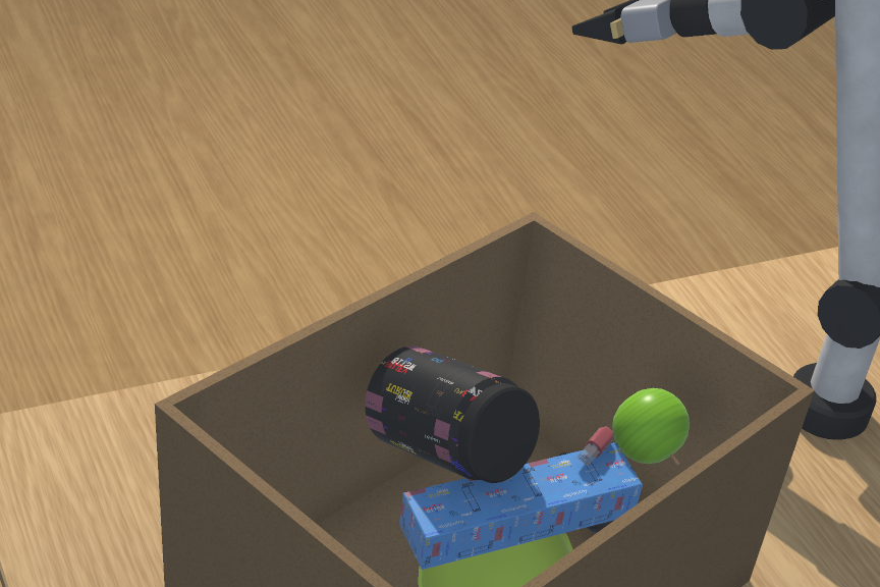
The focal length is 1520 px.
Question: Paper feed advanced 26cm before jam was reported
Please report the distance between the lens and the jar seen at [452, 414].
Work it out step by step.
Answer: Physical size ≈ 8.0 cm
Edge pixels: (434, 463), (470, 365)
Size in the image = √((470 − 434)² + (463 − 365)²) = 104 px
Depth = focal length × physical size / size in the image = 1520 × 8.0 / 104 = 116.9 cm
